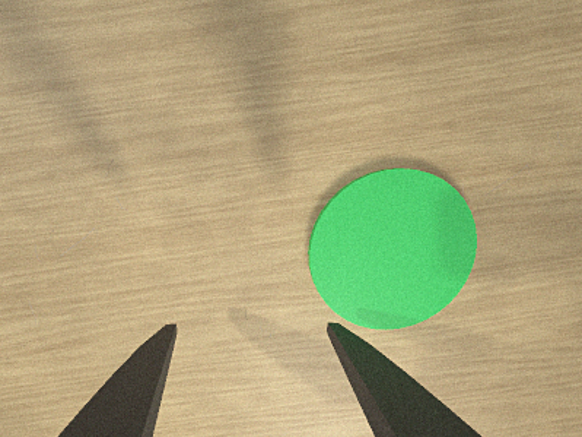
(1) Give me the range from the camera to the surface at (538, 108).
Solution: It's 19.8 cm away.
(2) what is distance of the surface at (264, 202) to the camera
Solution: About 18.3 cm from the camera.
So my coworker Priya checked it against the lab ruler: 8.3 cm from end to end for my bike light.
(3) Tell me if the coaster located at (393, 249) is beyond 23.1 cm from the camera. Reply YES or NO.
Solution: NO
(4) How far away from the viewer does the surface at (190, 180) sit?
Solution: Its depth is about 17.4 cm.
